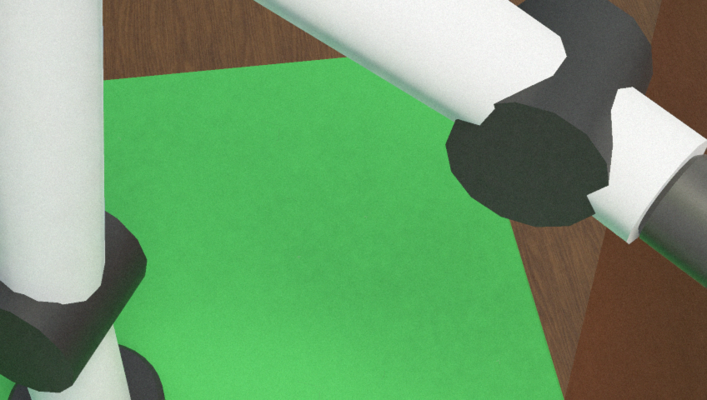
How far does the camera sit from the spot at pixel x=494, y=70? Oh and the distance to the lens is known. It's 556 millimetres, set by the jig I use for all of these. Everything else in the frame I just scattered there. 556 millimetres, as you mentioned.
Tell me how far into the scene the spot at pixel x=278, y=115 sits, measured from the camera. 1061 millimetres from the camera.
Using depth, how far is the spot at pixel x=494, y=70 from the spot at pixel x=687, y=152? 97 millimetres
